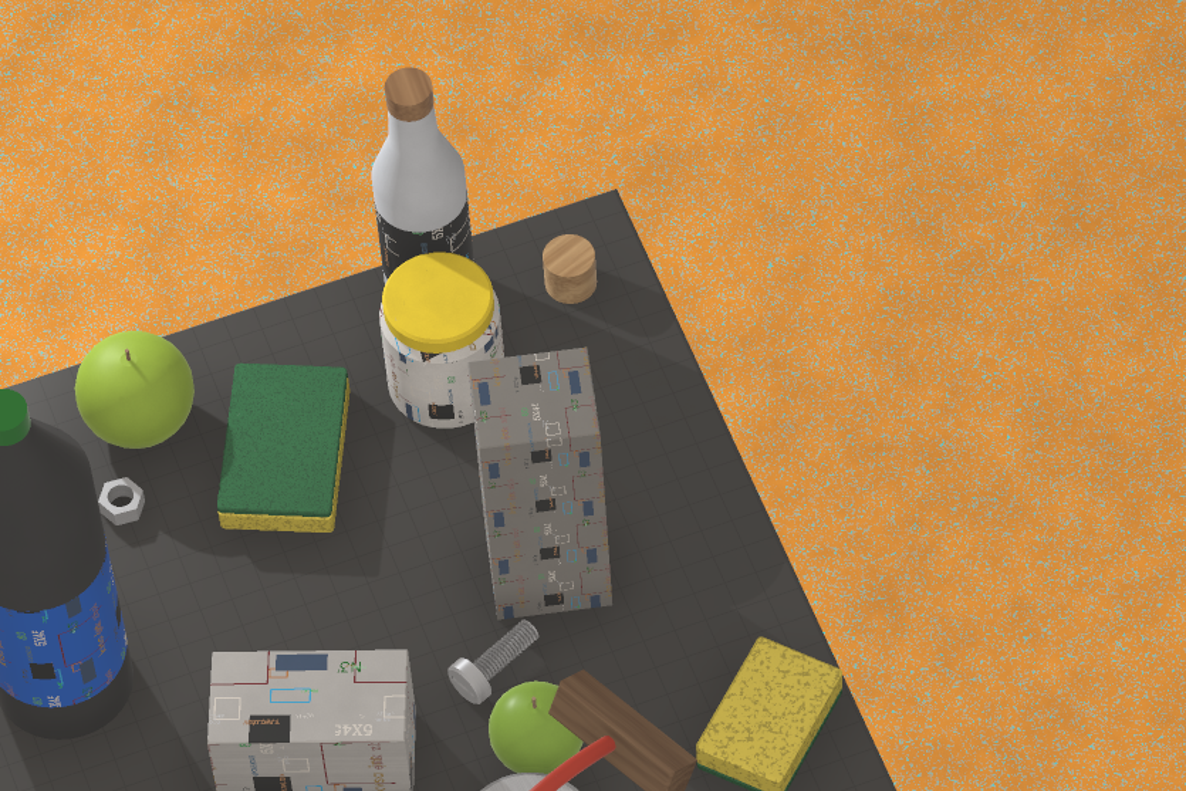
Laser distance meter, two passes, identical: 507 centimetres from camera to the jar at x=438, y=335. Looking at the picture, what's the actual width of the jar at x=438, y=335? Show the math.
Depth: about 507.0 cm, as given
Edge pixels: (384, 346), (502, 333)
Size in pixels = sqrt((502 - 384)^2 + (346 - 333)^2) = 119 px
Focal length: about 5730 px
Actual size = depth * size in pixels / focal length = 507.0 * 119 / 5730 = 10.5 cm
